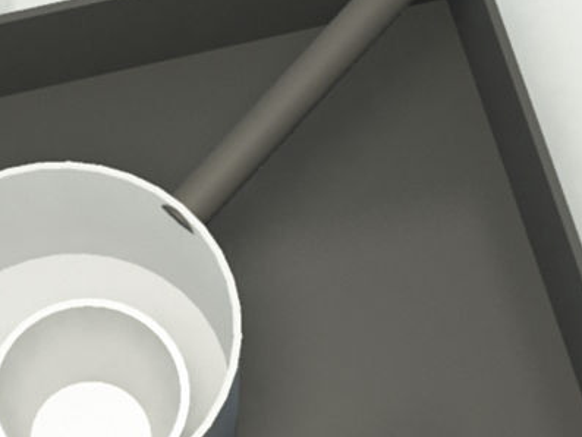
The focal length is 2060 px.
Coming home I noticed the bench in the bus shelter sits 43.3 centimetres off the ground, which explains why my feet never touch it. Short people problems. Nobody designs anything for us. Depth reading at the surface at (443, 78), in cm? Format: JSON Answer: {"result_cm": 109.9}
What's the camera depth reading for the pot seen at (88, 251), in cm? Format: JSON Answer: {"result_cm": 104.4}
